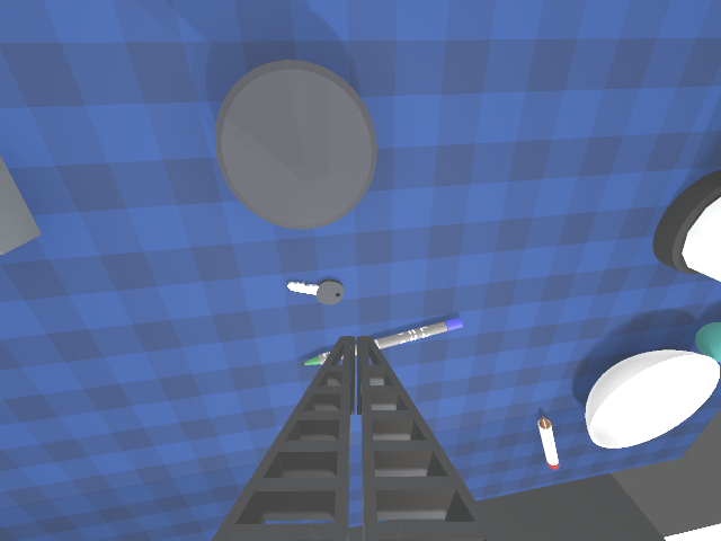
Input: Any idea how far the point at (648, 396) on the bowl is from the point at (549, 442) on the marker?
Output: About 13.2 cm.
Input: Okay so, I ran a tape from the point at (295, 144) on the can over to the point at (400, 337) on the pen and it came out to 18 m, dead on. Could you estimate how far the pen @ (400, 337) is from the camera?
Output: About 27.3 cm.
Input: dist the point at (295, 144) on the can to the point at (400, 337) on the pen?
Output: About 18 cm, going by the photo. Is 18 m a typo?
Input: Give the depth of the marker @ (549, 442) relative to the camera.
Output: About 38.7 cm.
